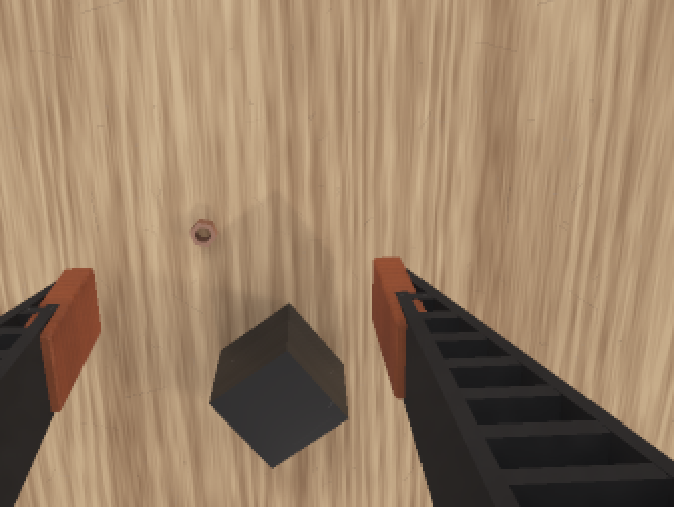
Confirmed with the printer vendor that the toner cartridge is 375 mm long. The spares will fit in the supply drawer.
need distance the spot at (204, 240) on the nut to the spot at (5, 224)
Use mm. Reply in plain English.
Straight-line distance, the spot at (204, 240) on the nut to the spot at (5, 224): 82 mm.
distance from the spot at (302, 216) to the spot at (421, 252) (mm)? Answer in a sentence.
The segment joining the spot at (302, 216) and the spot at (421, 252) has a length of 51 mm.
